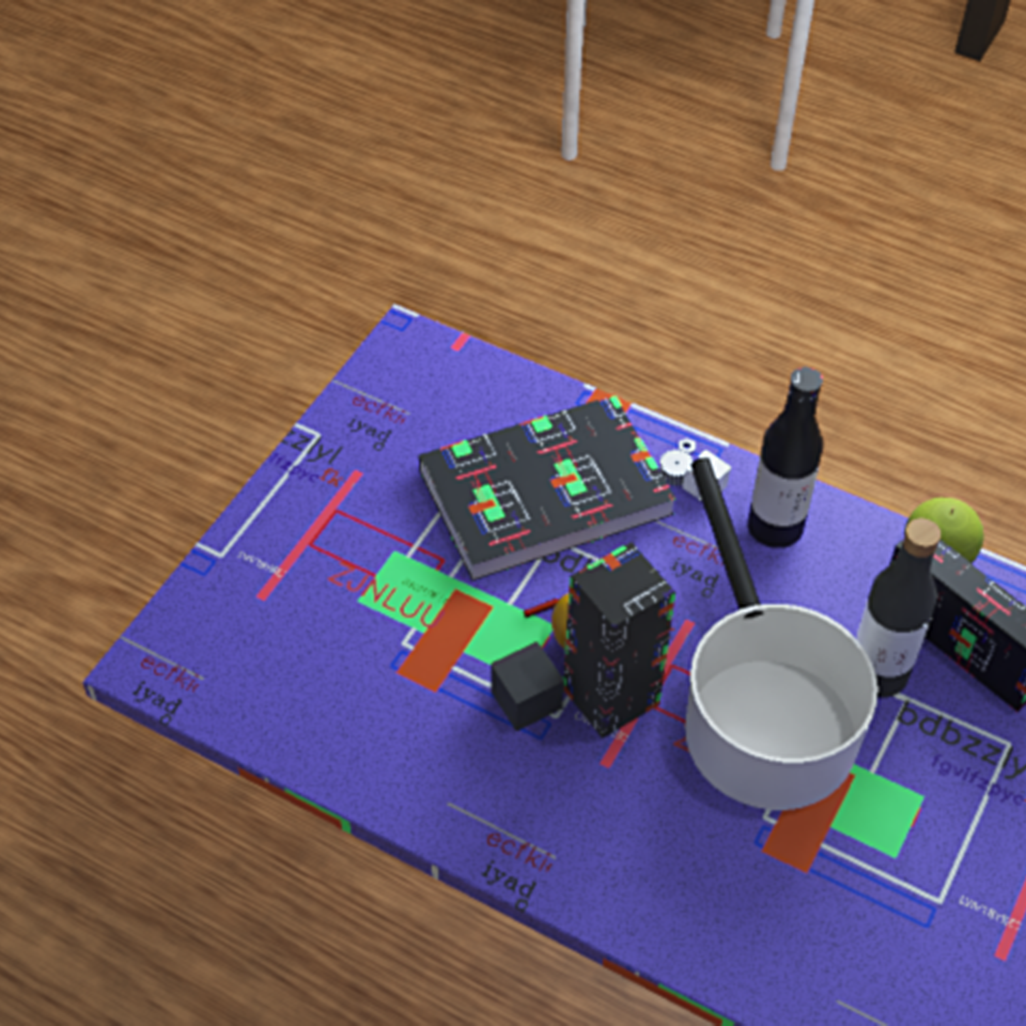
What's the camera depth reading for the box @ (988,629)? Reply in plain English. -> I'd estimate 1.68 meters.
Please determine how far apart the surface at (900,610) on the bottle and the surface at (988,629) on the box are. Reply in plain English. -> My estimate is 0.12 meters.
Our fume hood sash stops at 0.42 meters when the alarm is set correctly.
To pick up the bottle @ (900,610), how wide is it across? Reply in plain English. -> 0.06 meters
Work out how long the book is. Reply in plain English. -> Around 0.23 meters long.
